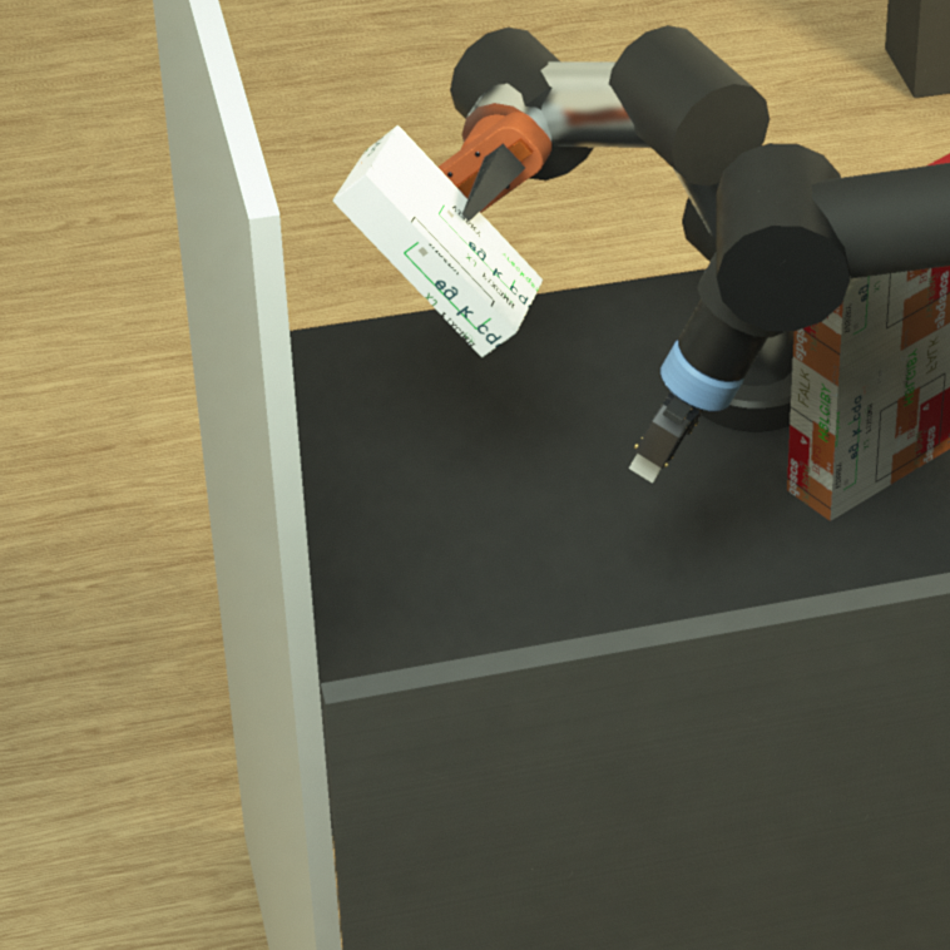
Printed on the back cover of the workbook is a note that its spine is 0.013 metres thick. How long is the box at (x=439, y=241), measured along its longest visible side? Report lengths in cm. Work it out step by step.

Depth ≈ 244.8 cm
Edge pixels: (361, 158), (518, 326)
Span in pixels = √((518 - 361)² + (326 - 158)²) = 230 px
Focal length ≈ 3060 px
Actual span = depth · span in pixels / focal length = 244.8 · 230 / 3060 = 18.4 cm
